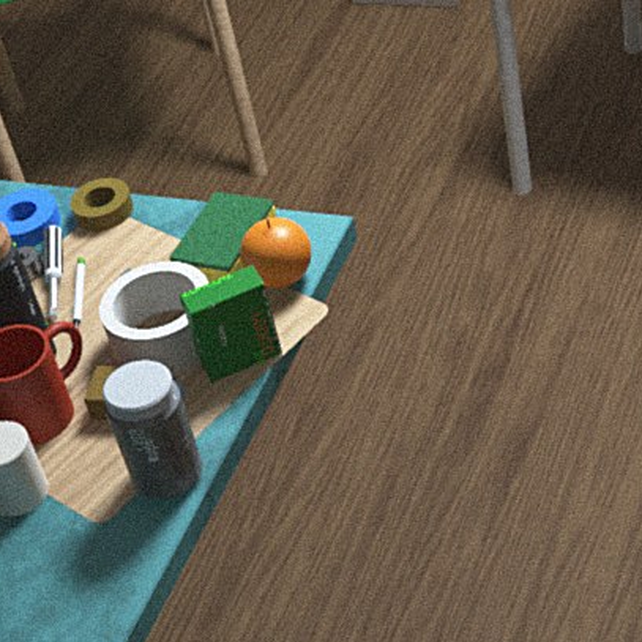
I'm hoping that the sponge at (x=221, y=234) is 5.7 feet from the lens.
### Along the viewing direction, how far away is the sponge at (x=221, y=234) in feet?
5.2

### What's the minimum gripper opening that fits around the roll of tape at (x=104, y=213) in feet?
0.2

